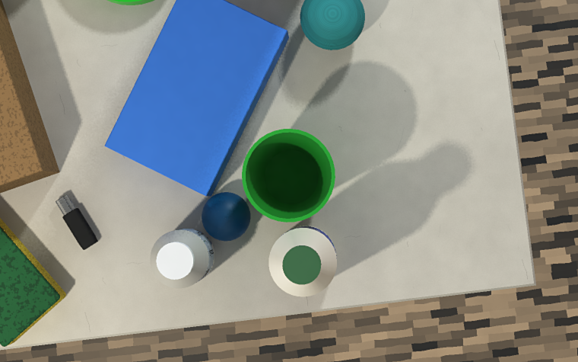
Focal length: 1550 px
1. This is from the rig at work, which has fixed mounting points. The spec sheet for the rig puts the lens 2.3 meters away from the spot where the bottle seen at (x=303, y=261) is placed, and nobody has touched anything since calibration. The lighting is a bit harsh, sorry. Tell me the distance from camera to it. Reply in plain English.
The depth is 2.3 meters.
